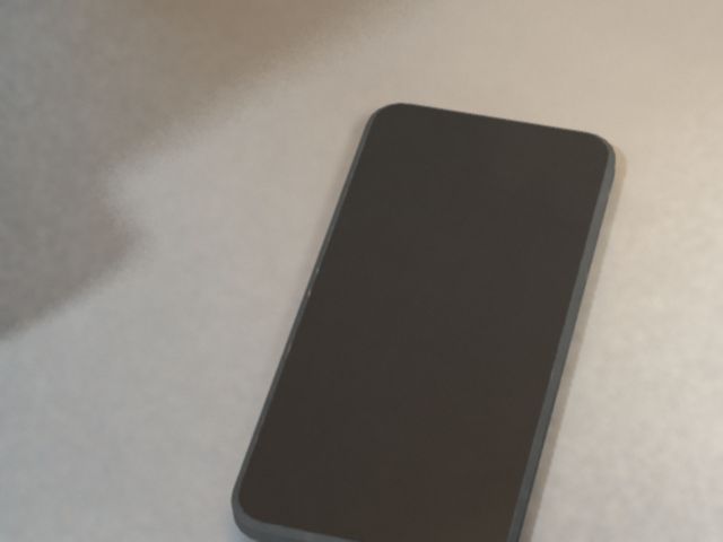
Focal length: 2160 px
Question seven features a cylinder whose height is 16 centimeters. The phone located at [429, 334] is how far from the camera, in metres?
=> 0.559
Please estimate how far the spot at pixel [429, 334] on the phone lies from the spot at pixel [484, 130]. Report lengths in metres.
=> 0.073
